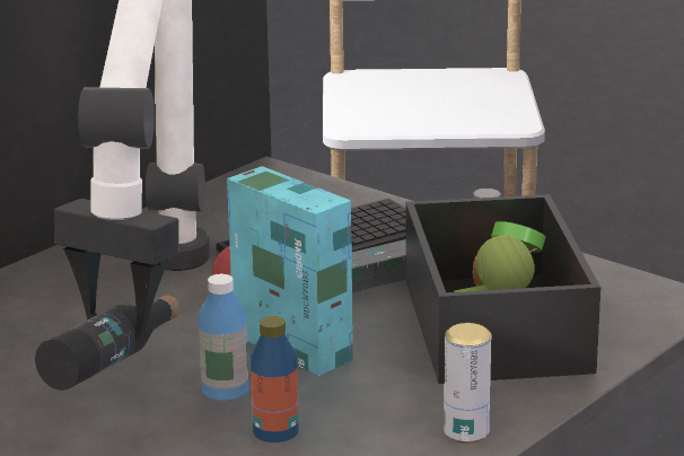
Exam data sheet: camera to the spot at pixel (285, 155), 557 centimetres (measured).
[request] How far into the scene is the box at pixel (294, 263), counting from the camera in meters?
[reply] about 2.62m
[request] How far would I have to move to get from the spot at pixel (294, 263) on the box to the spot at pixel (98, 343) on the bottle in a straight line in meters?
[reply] about 0.35m
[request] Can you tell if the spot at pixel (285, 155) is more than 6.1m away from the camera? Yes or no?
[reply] no
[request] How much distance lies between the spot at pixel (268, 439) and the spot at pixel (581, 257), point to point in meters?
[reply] about 0.57m
